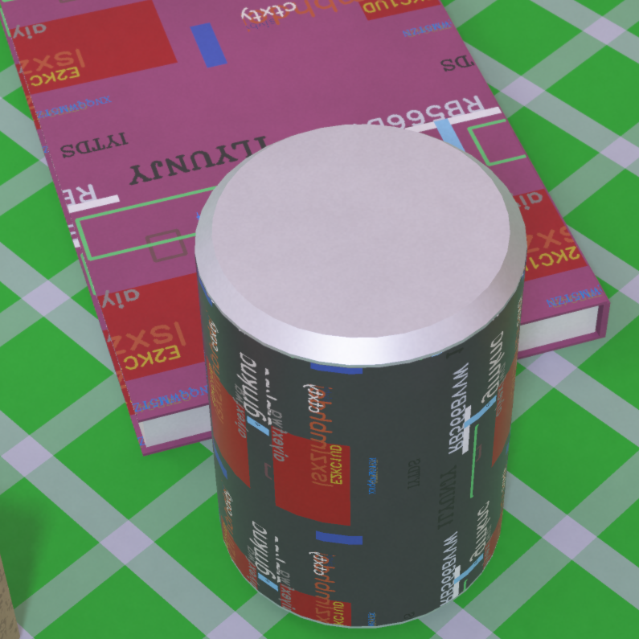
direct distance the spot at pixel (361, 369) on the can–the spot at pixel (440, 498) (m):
0.056
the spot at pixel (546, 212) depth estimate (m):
0.566
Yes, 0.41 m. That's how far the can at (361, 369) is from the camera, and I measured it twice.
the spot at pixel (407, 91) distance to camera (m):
0.6
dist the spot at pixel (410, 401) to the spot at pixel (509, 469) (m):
0.109
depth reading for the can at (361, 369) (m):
0.41
